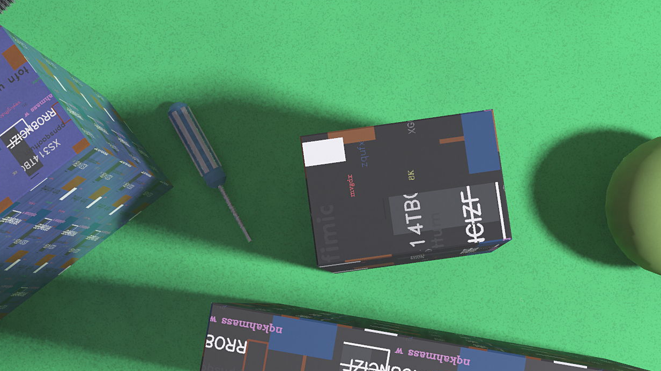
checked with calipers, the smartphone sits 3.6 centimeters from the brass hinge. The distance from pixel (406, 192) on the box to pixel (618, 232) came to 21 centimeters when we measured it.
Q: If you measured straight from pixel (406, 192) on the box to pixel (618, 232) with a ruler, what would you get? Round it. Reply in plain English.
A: 21 centimeters
